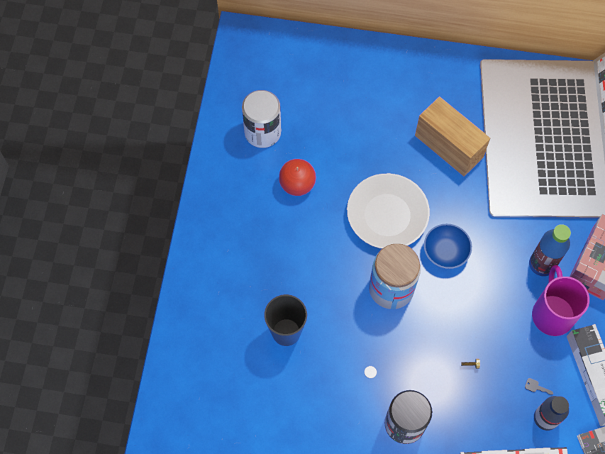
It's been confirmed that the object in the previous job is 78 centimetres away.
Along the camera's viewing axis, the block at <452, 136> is 197 centimetres out.
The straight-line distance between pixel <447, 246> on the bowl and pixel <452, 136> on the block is 21 centimetres.
